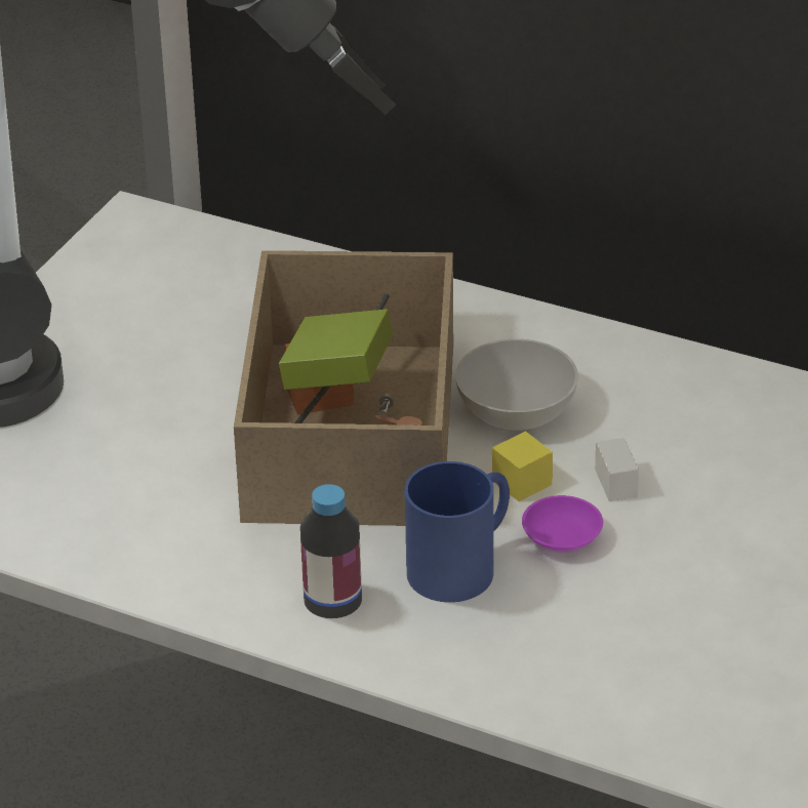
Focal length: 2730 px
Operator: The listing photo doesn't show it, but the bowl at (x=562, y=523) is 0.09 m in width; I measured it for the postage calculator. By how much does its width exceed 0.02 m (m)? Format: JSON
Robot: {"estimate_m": 0.07}
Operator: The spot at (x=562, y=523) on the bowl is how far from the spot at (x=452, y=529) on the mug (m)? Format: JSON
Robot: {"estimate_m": 0.2}
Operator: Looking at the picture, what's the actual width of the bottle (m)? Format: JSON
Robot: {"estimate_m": 0.06}
